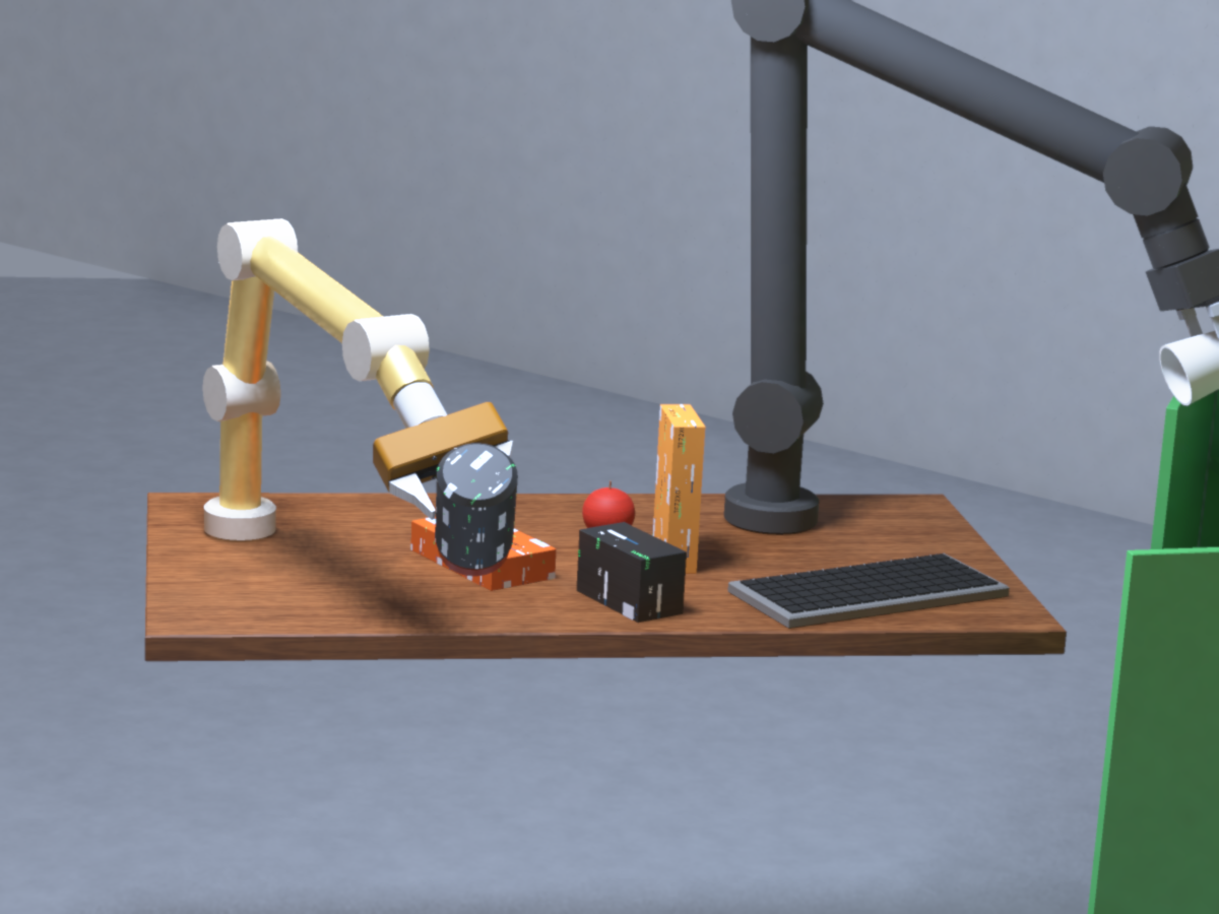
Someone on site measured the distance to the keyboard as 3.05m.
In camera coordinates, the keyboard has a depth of 3.05m.
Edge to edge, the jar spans 0.08m.
